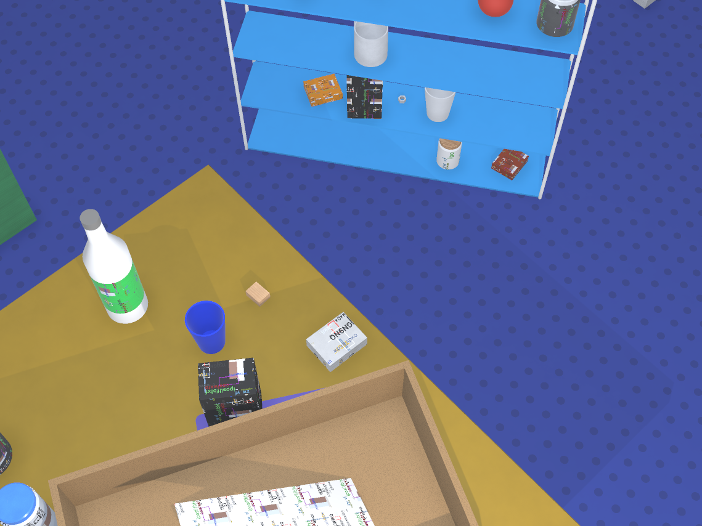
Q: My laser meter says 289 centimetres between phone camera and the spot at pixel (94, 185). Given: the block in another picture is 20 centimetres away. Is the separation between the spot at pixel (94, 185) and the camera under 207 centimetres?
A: No.
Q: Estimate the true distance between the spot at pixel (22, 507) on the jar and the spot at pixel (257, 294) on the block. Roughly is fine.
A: About 56 centimetres.
